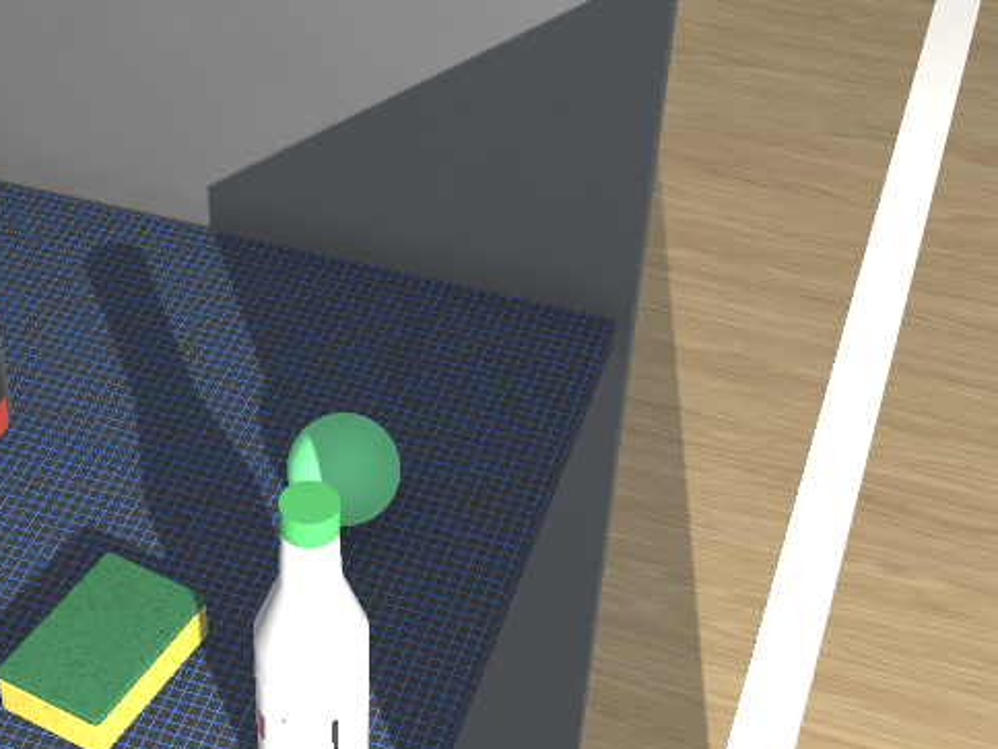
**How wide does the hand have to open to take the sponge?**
approximately 7.8 cm

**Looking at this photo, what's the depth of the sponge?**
approximately 120.2 cm

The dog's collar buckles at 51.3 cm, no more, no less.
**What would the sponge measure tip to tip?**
approximately 11.5 cm

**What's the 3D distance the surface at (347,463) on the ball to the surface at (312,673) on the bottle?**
approximately 24.3 cm

